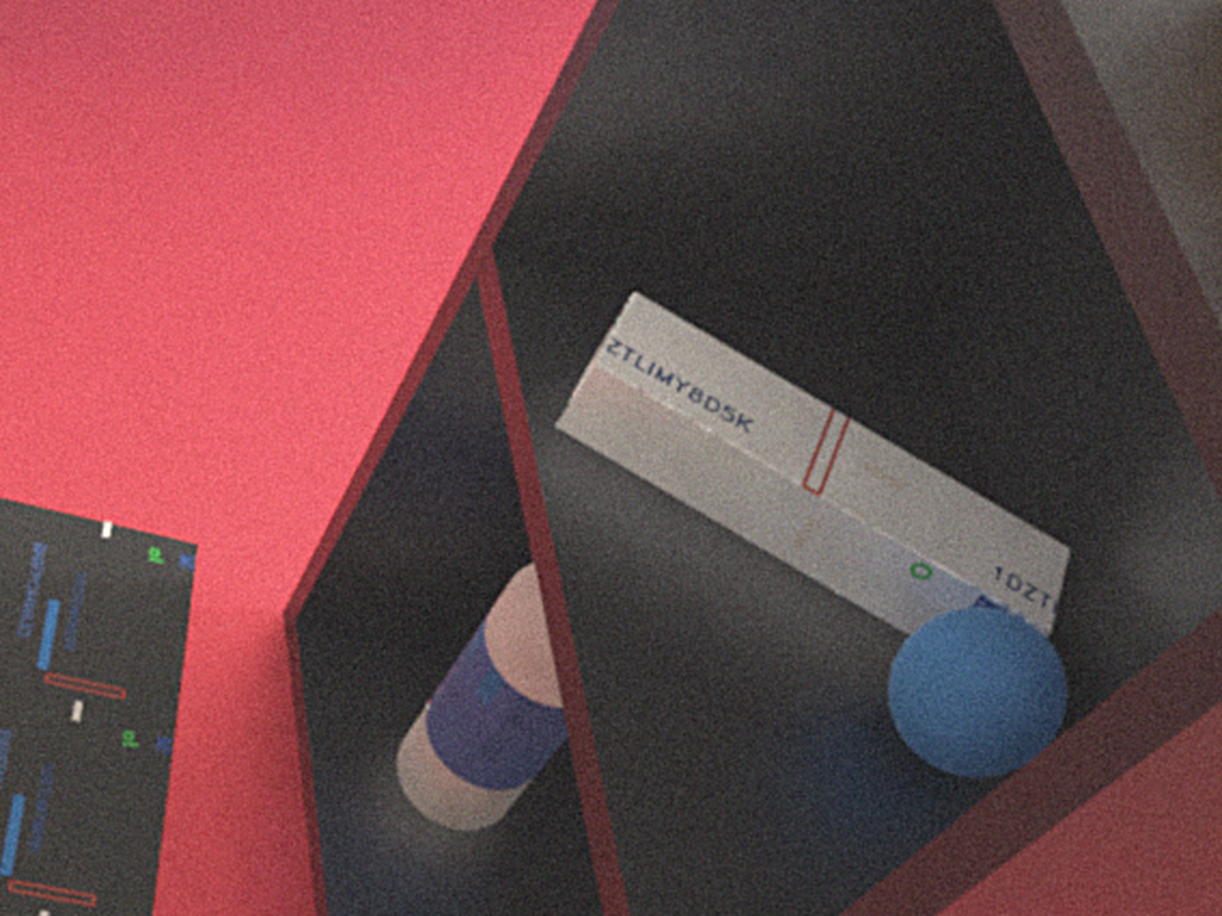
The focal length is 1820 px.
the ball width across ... 2.2 in.
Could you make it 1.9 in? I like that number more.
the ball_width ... 2.2 in.
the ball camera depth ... 22.9 in.
